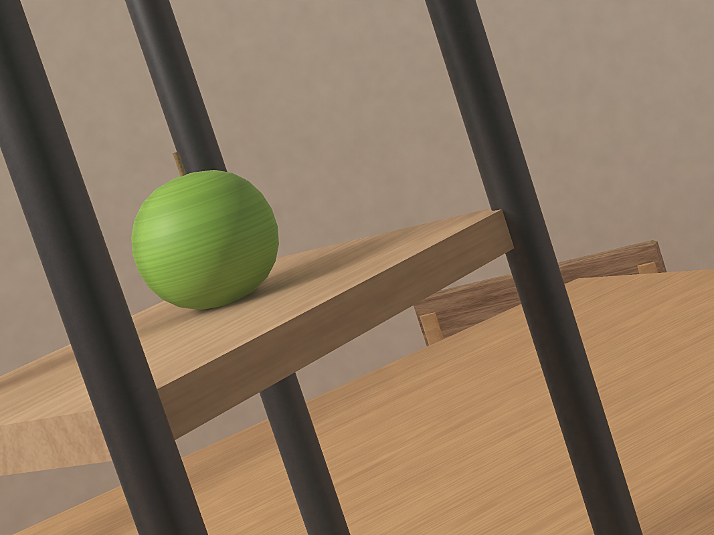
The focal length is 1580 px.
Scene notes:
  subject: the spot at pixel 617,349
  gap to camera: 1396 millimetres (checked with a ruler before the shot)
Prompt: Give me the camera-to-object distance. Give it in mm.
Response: 1396

